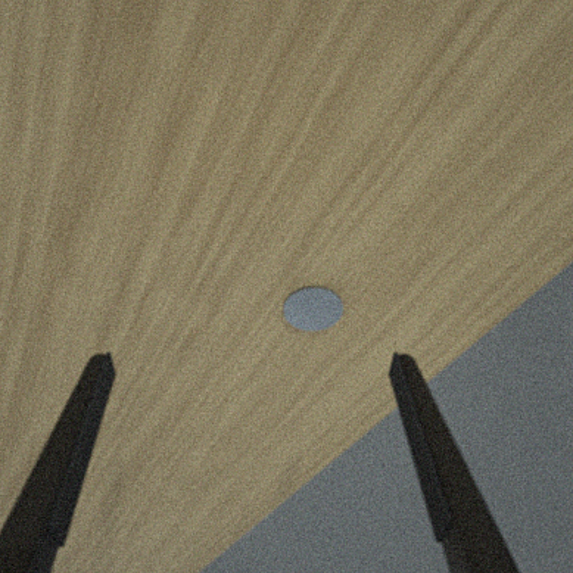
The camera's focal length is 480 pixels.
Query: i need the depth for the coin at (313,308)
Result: approximately 0.174 meters
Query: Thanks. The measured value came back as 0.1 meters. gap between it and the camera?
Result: 0.1 meters
